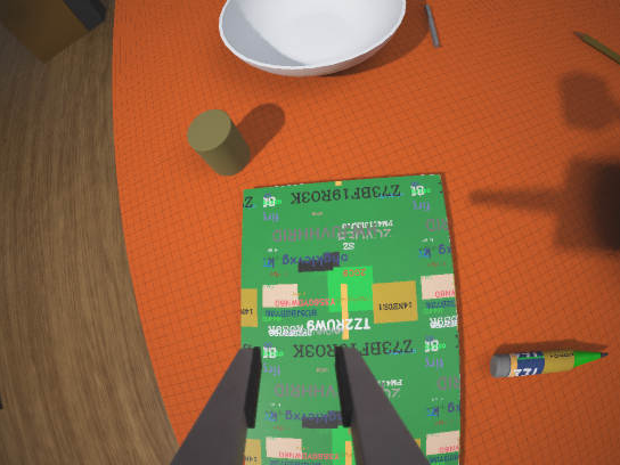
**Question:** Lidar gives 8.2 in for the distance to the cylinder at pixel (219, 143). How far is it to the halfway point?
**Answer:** That would be 4.1 in.

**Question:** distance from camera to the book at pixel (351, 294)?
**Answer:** 8.1 in from the camera.

